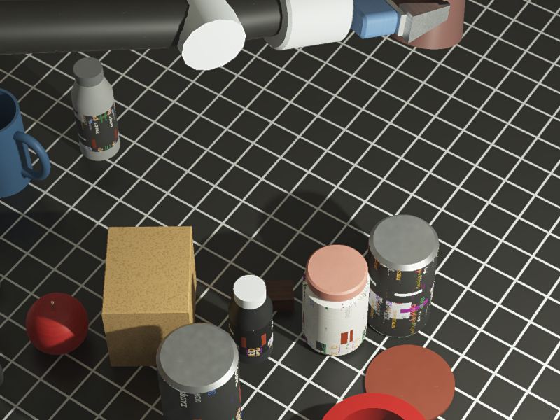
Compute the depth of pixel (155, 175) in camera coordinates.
1.58 m
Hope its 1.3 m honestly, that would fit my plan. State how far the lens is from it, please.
1.58 m
